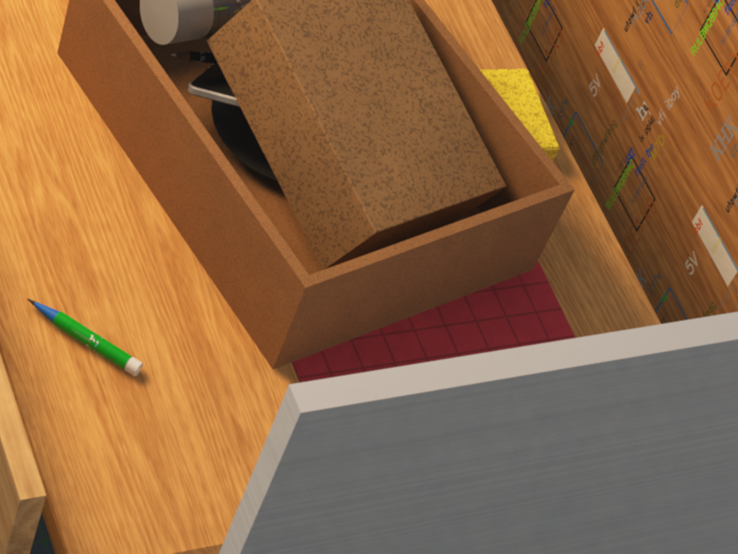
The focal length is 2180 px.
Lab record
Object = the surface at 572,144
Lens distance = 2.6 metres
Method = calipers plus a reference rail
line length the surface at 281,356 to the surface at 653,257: 0.83 metres
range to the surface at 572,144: 2.6 metres
